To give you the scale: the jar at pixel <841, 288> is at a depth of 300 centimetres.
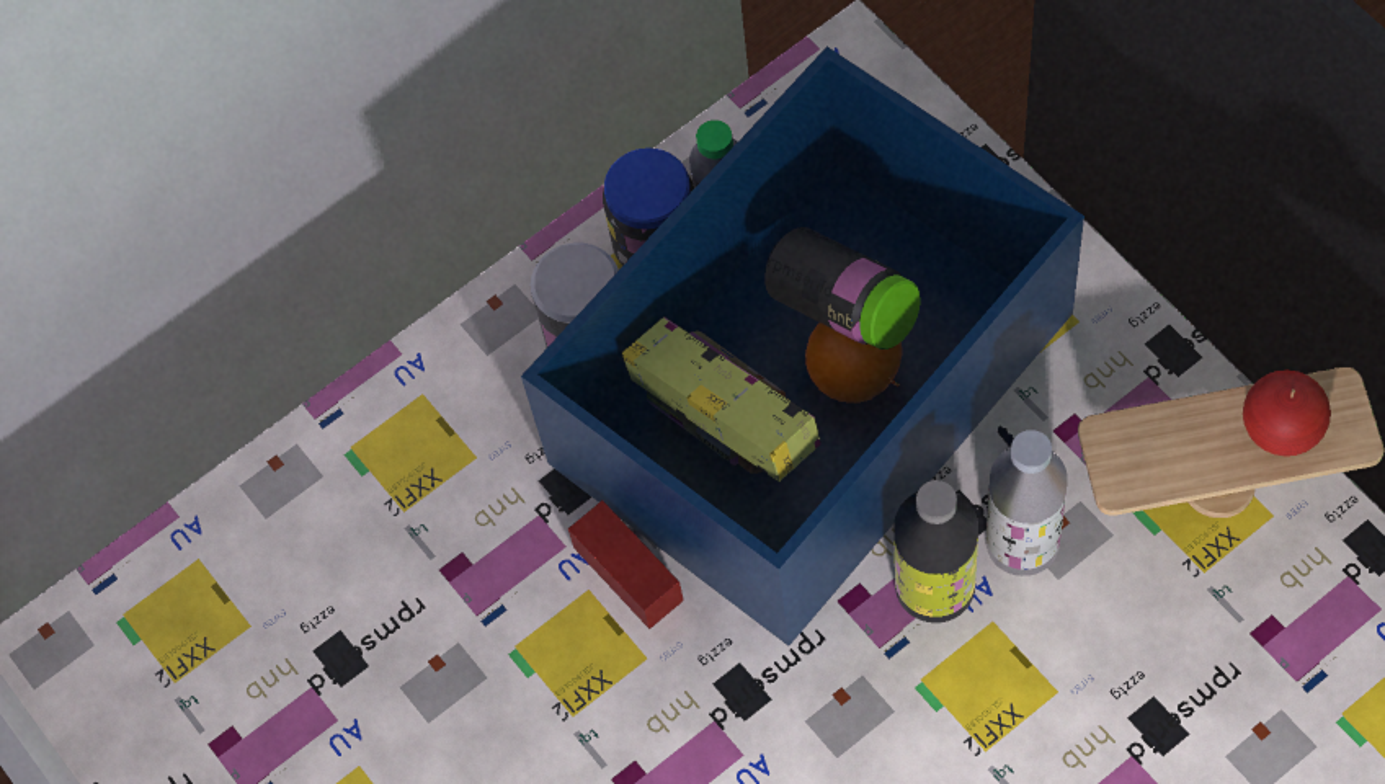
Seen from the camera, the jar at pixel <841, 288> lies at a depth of 300 centimetres.
